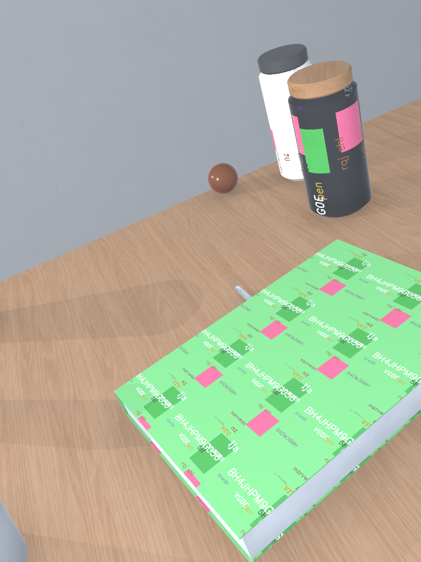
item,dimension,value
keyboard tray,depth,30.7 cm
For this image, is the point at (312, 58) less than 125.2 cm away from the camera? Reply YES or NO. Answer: YES
